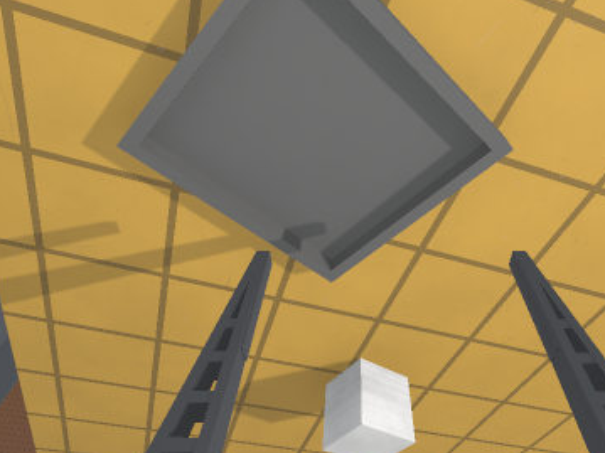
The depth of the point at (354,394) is 9.3 inches.
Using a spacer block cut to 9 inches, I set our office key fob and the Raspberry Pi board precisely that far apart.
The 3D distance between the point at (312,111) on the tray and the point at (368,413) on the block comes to 6.6 inches.
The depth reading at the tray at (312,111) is 5.5 inches.
